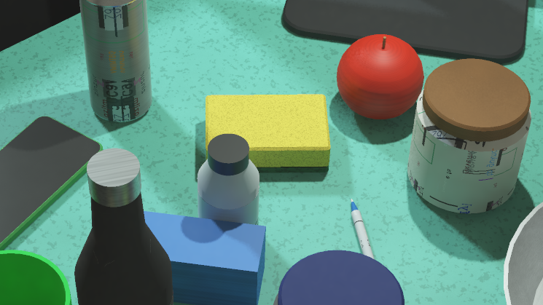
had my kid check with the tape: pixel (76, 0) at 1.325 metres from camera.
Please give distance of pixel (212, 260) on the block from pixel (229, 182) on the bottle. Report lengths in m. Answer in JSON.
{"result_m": 0.057}

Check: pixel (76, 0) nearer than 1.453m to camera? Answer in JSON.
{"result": true}

